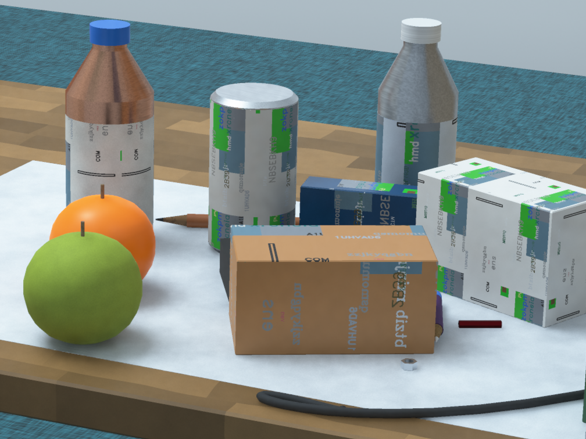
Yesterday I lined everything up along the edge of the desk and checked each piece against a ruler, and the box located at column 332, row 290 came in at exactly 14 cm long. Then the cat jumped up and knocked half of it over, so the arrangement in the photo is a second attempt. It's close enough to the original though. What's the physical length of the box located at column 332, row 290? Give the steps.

Real size: about 14.0 cm (given)
So the length is 14.0 cm.
